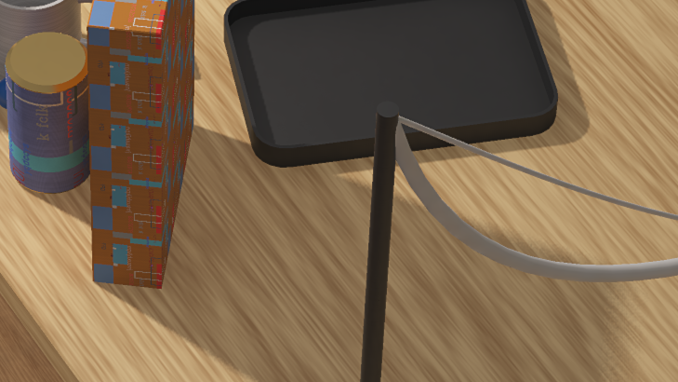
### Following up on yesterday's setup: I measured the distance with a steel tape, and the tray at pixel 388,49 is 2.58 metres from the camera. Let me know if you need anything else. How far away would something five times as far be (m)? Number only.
12.9

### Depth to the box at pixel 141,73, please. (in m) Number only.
2.27

